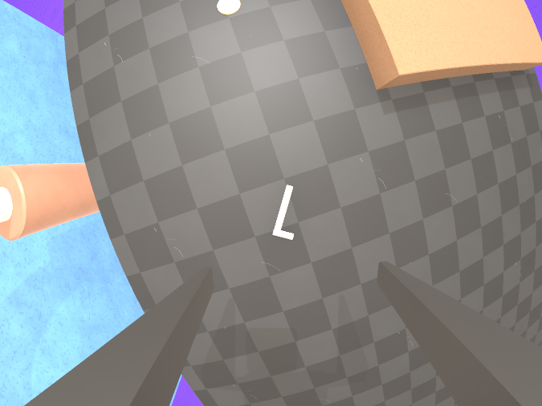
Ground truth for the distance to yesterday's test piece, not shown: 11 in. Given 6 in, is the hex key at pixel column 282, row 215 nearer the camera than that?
No
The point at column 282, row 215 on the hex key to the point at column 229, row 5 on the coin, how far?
8 in
